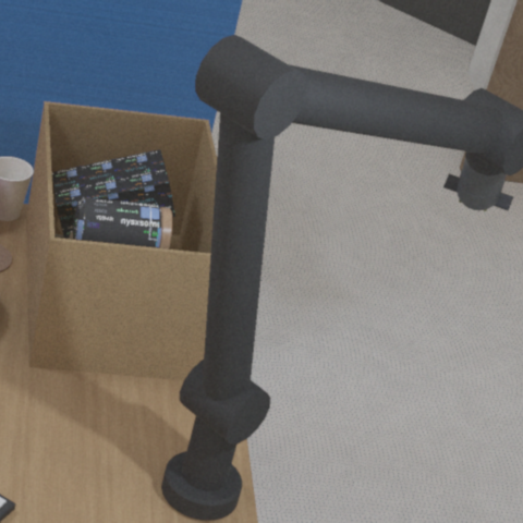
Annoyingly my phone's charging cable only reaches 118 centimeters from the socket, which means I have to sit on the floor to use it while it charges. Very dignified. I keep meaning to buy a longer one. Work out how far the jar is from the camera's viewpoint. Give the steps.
Physical size ≈ 13.9 cm
Edge pixels: (74, 218), (171, 227)
Size in pixels = √((171 - 74)² + (227 - 218)²) = 97 px
Focal length ≈ 1470 px
Distance = focal length × physical size / size in pixels = 1470 × 13.9 / 97 = 210.6 cm
